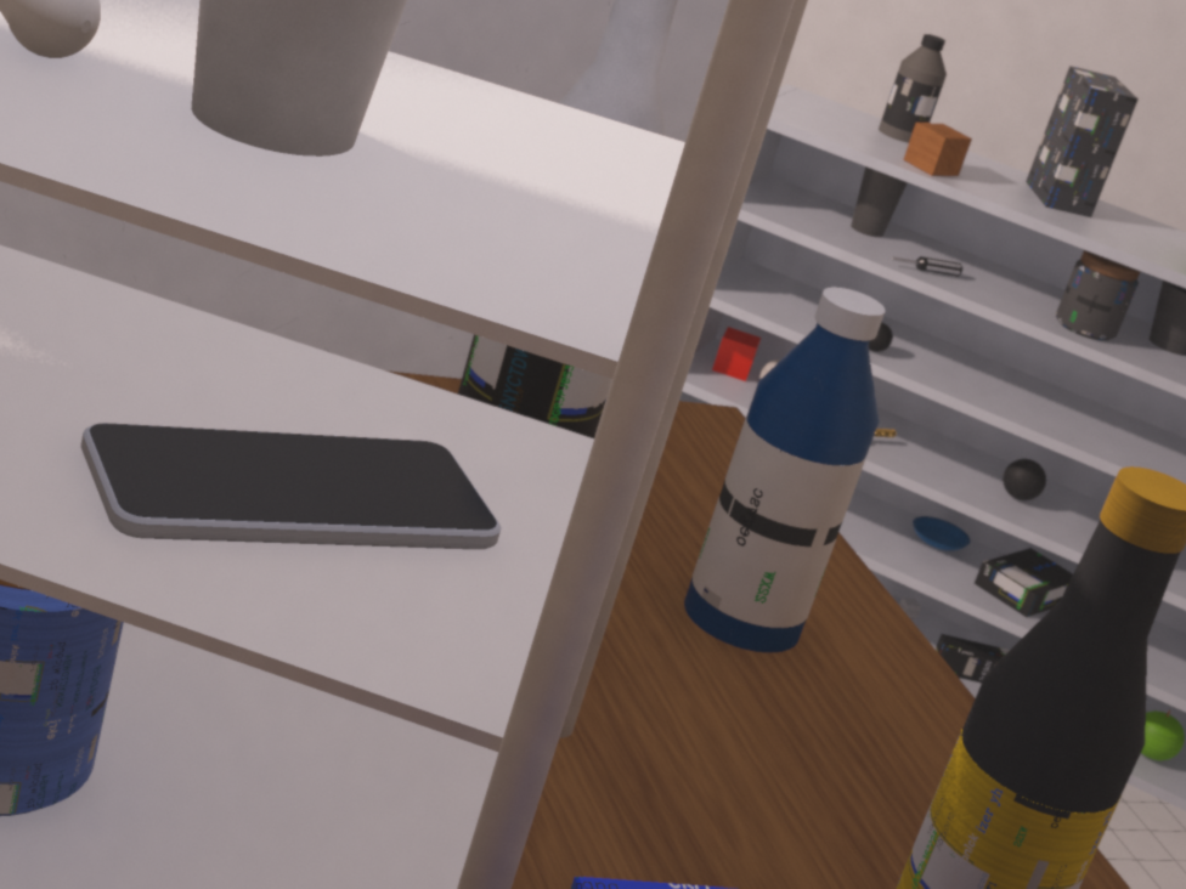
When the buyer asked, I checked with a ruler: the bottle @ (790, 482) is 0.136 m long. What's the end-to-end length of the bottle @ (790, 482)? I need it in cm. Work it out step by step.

Real span = 13.6 cm (given)
No estimate is needed, so the answer is 13.6 cm.
